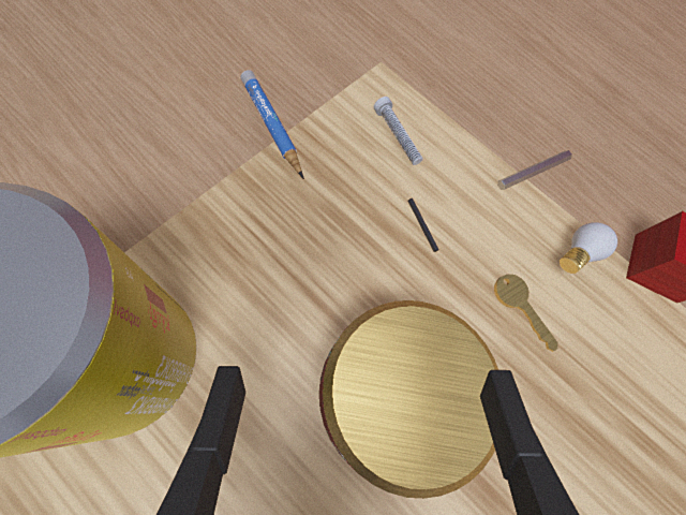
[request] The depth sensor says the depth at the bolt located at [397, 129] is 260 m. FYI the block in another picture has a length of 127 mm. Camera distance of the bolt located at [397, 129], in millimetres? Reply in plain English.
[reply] I think there's been a mix-up: it looks like 260 mm, not 260 m.
